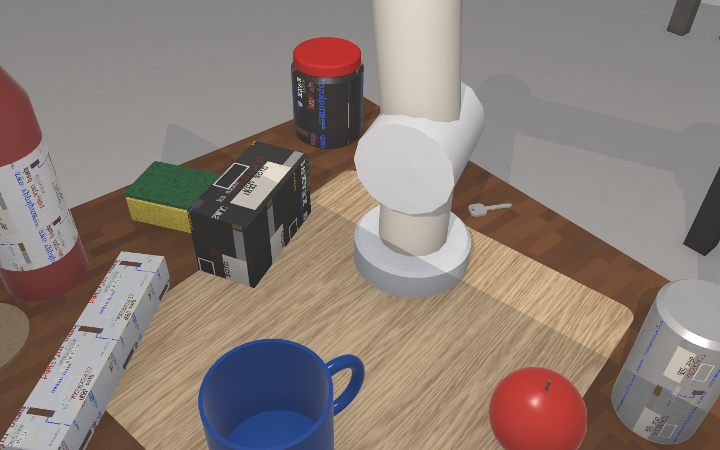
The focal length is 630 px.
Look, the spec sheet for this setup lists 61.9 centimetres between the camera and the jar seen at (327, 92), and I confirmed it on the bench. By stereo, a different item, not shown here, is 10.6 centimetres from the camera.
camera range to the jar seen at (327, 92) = 61.9 centimetres
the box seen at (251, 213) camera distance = 48.1 centimetres
